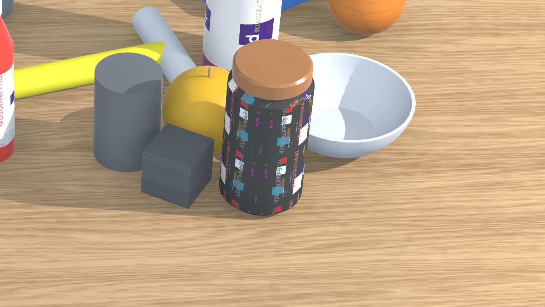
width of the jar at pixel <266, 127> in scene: 0.07 metres
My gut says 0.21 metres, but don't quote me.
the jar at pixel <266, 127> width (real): 0.07 metres
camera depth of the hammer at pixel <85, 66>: 1.48 metres
